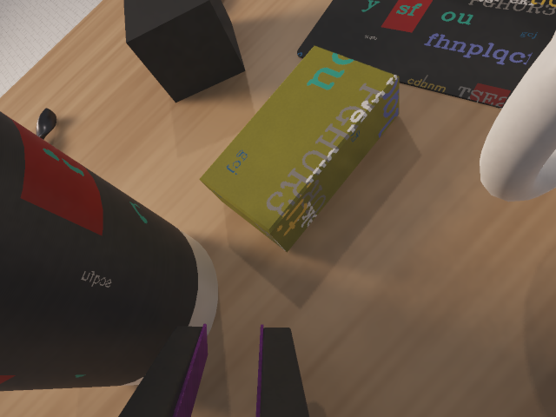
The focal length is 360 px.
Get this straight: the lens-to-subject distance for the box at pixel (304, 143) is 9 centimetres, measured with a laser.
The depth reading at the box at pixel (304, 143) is 9 centimetres.
